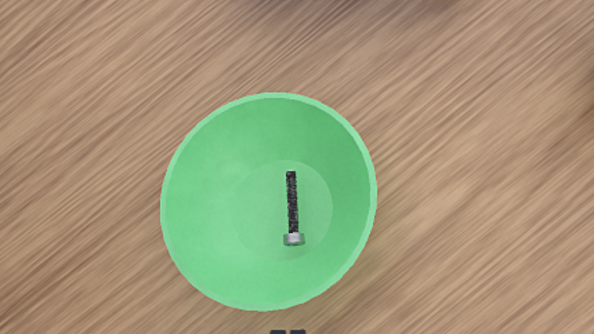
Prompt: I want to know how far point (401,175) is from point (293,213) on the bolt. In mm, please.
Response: About 62 millimeters.

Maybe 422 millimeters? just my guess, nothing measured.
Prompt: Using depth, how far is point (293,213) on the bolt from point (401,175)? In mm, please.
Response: Just about 62 millimeters.

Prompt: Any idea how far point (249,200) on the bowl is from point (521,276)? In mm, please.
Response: Looks like 147 millimeters.

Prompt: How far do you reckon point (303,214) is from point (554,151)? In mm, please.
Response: I get 136 millimeters.

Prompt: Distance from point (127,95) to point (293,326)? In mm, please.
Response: Close to 177 millimeters.

